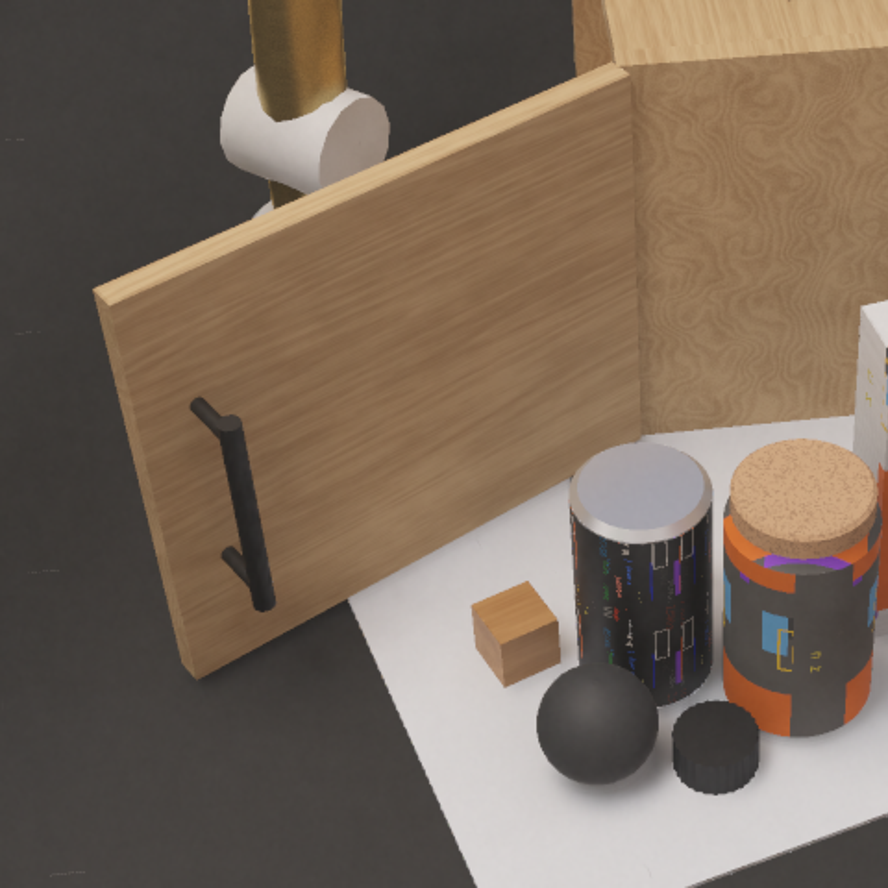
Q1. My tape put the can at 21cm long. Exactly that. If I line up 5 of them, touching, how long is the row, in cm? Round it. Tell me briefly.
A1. That would be 105cm.

